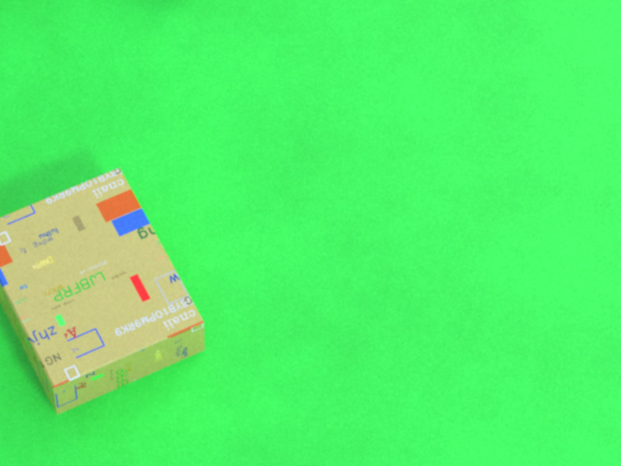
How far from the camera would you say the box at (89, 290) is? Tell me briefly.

Somewhere near 43.8 inches.

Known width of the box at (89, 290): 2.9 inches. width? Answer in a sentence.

You said it's 2.9 inches.

